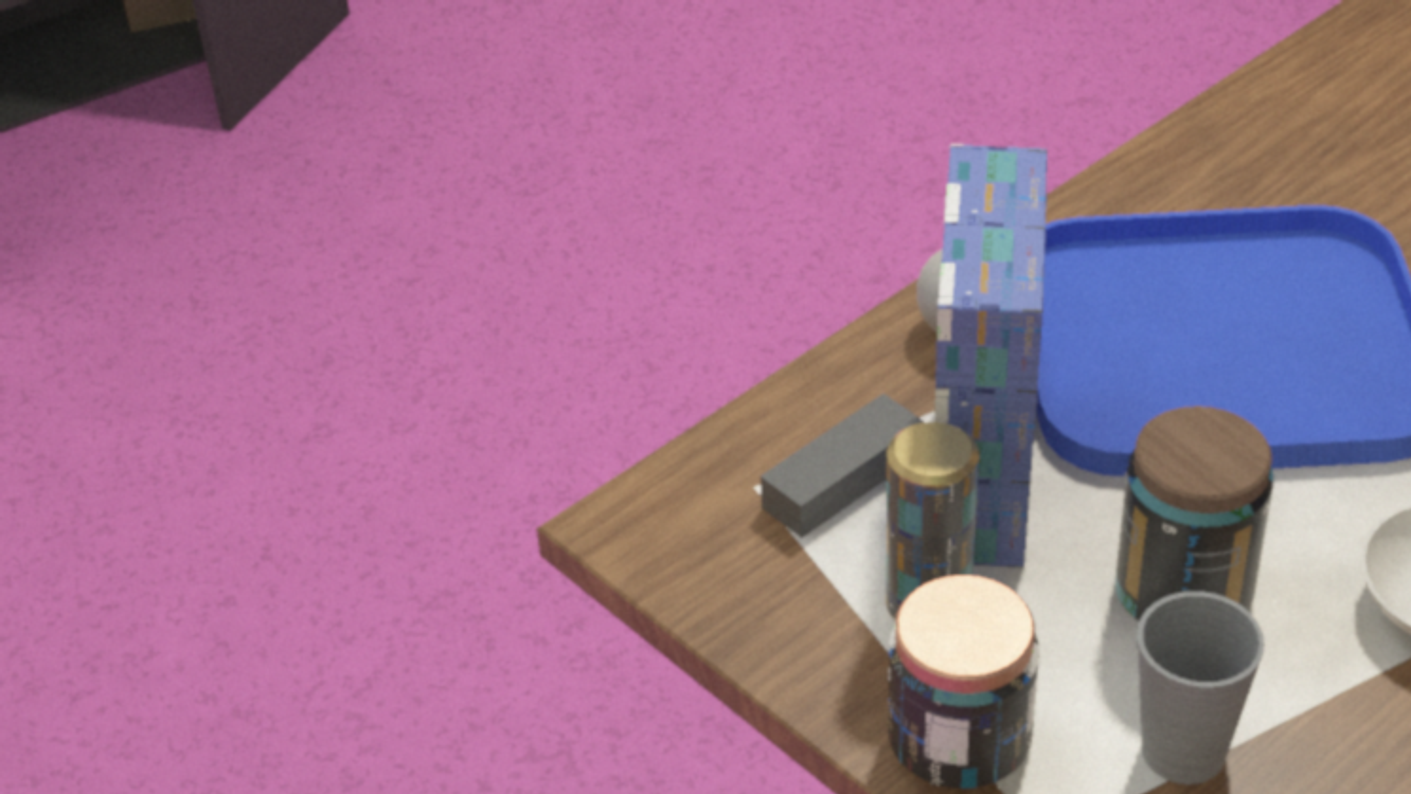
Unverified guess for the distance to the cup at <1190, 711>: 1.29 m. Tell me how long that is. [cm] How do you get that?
Depth ≈ 136.2 cm
Edge pixels: (1156, 772), (1215, 596)
Span in pixels = √((1215 − 1156)² + (772 − 596)²) = 186 px
Focal length ≈ 2400 px
Actual span = depth × span in pixels ÷ focal length = 136.2 × 186 ÷ 2400 = 10.6 cm
